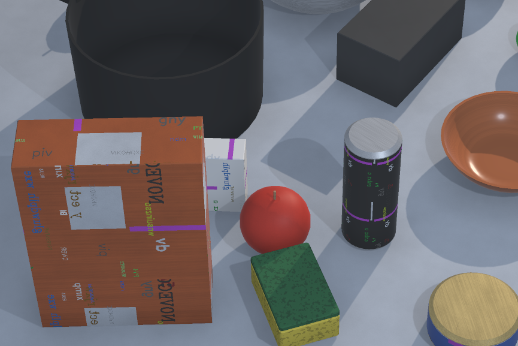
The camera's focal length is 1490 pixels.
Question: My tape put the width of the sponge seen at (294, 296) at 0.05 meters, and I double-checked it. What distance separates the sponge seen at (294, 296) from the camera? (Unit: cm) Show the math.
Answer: Actual size ≈ 5.0 cm (your figure)
Edges: (263, 308), (326, 282)
Size in pixels = √((326 − 263)² + (308 − 282)²) = 68 px
Distance from the camera = focal length × actual size ÷ size in pixels = 1490 × 5.0 ÷ 68 = 109.6 cm
